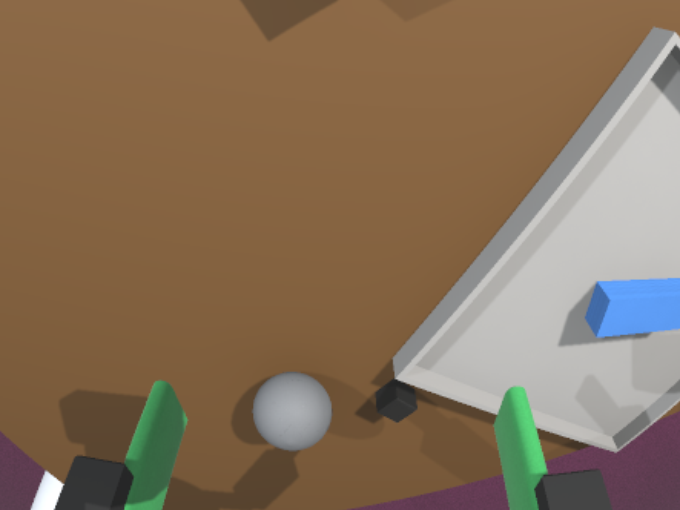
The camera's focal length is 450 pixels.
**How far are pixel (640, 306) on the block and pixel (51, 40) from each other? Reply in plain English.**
As the crow flies, pixel (640, 306) on the block to pixel (51, 40) is 30.2 centimeters.

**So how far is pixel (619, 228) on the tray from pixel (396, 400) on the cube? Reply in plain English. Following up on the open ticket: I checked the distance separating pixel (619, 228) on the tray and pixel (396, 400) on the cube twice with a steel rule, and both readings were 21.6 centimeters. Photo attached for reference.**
Pixel (619, 228) on the tray and pixel (396, 400) on the cube are 21.6 centimeters apart.

